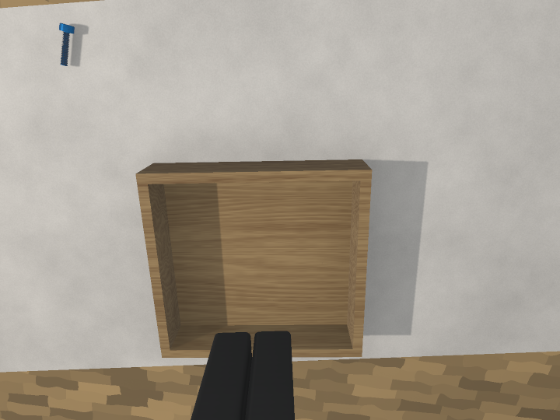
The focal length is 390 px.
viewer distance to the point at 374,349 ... 0.288 meters.
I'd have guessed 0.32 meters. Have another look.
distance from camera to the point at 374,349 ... 0.288 meters.
